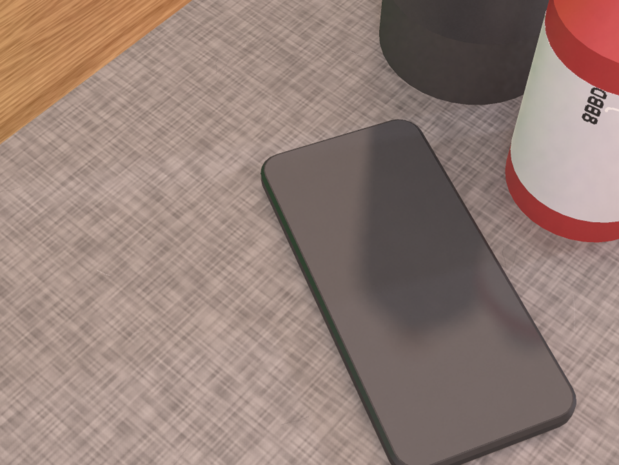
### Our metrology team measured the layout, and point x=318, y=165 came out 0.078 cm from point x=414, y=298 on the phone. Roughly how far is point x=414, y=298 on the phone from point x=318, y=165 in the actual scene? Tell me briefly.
About 7.8 cm, going by the photo. Is 0.078 cm a typo?

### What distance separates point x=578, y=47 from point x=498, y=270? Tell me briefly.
10.2 cm

